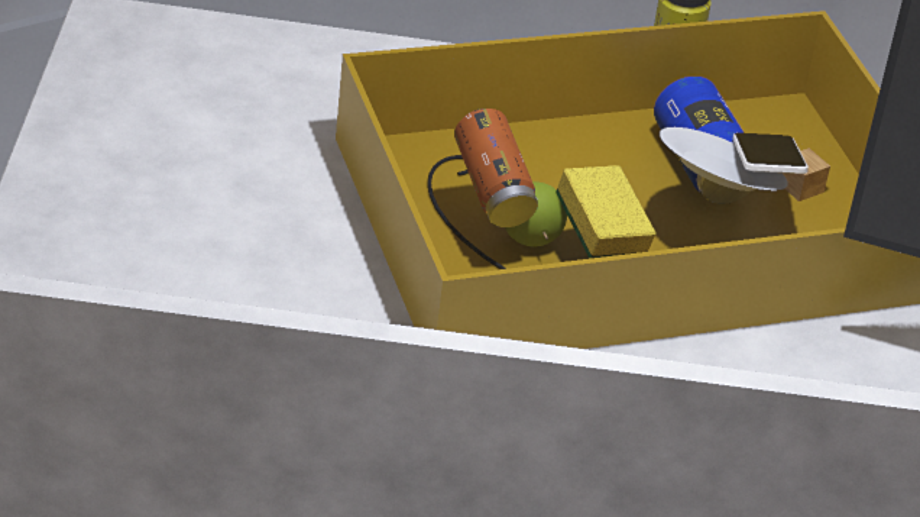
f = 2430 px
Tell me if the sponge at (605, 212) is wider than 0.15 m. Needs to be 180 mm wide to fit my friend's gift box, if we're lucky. no
